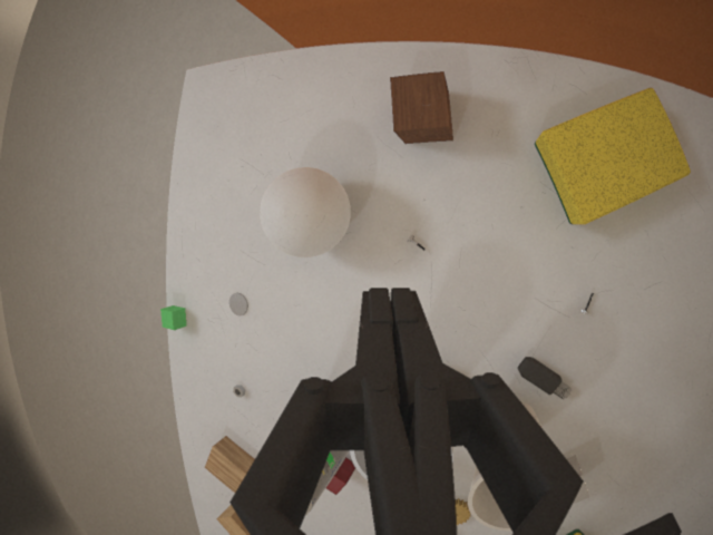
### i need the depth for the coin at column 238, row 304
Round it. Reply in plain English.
The camera is 14 inches from the coin at column 238, row 304.

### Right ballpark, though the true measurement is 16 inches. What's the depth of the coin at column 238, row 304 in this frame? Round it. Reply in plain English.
According to the information above, 16 inches.

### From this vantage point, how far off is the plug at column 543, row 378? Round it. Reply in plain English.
Depth: 11 inches.

